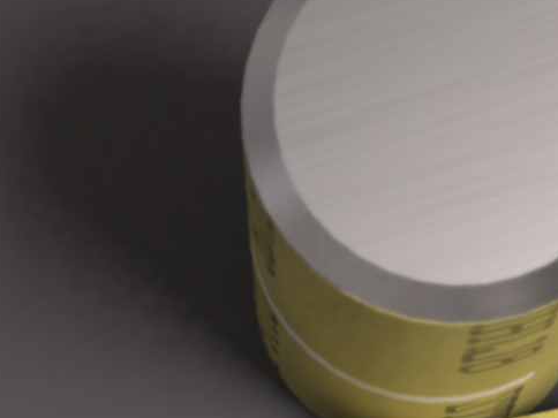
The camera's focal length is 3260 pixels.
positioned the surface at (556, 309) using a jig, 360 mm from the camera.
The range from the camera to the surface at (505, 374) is 400 mm.
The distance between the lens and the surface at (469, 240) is 352 mm.
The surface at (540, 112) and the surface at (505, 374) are 55 mm apart.
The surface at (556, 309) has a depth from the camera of 360 mm.
